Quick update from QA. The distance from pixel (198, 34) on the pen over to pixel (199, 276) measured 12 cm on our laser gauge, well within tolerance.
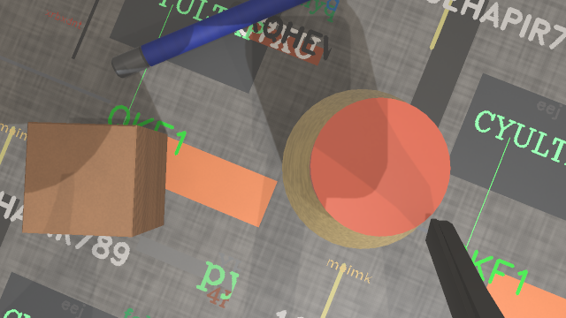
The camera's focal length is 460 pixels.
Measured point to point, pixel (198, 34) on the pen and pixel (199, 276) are 12 cm apart.
